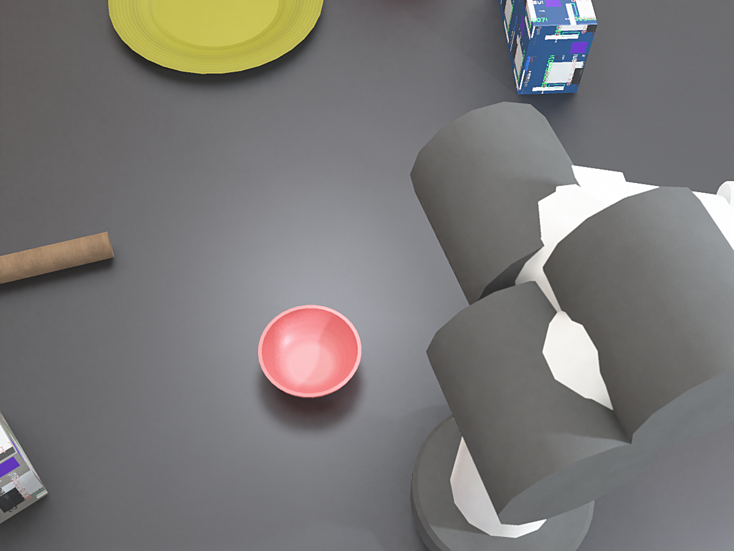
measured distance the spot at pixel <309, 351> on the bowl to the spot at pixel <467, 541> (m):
0.22
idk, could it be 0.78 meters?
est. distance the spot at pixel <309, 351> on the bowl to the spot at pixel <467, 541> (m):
0.22
